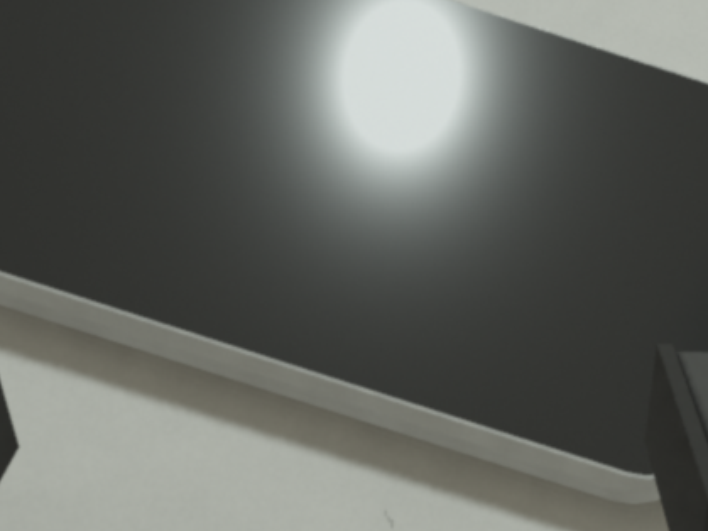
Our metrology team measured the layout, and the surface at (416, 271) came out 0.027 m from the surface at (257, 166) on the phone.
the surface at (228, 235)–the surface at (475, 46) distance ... 0.049 m
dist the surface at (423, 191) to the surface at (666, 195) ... 0.036 m
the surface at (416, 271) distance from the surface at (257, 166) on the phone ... 0.027 m
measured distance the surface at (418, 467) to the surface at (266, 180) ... 0.045 m
